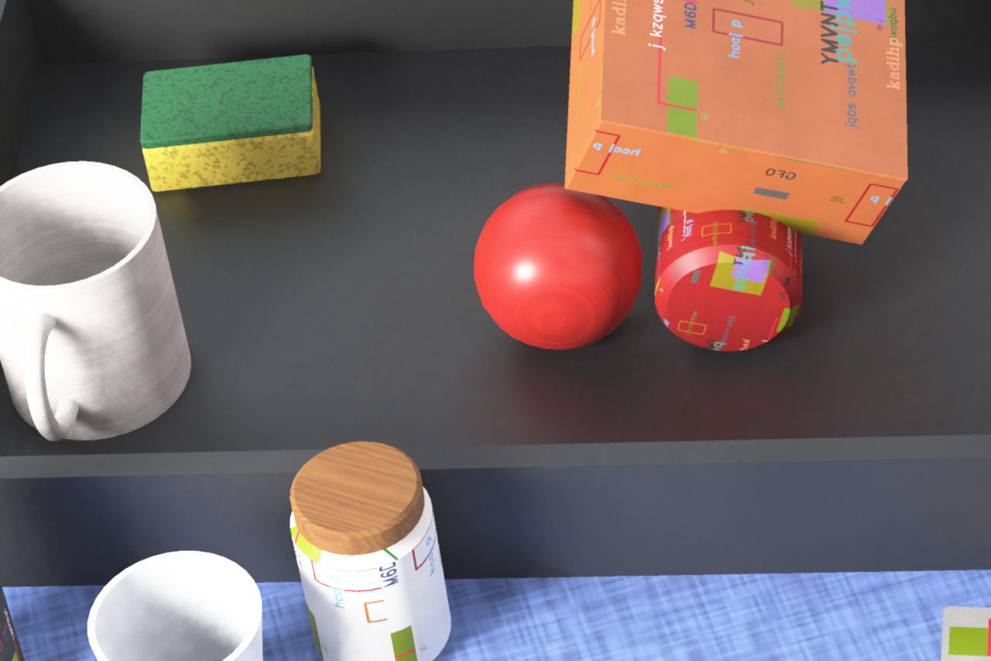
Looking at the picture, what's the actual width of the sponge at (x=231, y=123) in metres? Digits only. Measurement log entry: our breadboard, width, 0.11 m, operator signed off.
0.07

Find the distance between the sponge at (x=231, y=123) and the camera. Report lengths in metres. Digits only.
1.71

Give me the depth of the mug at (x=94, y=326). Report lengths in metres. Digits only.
1.56

